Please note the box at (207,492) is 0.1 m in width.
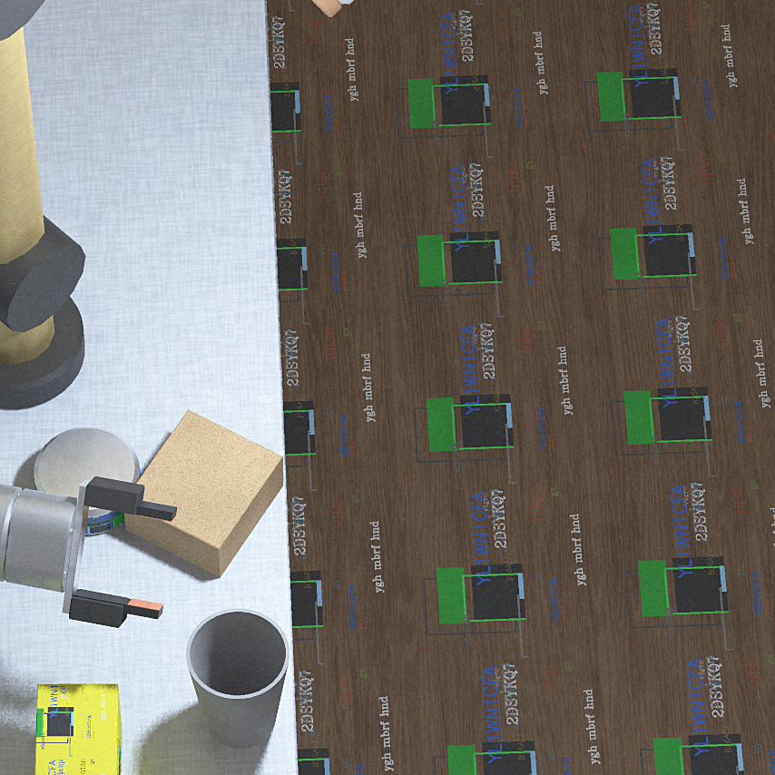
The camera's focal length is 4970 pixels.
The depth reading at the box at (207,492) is 4.1 m.
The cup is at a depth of 4 m.
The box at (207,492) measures 0.1 m across.
